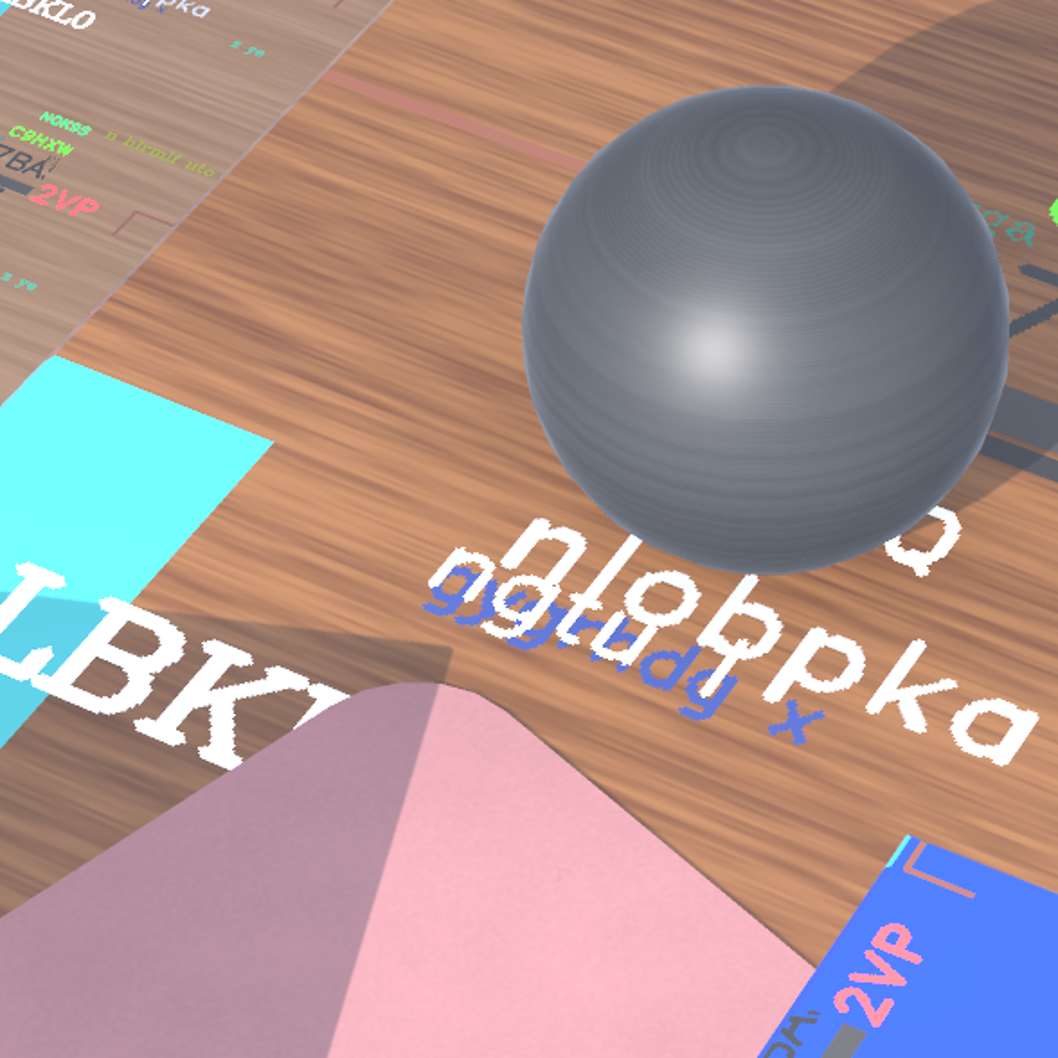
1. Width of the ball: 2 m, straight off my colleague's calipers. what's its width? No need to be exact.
I think there's been a mix-up: it looks like 2 in, not 2 m.
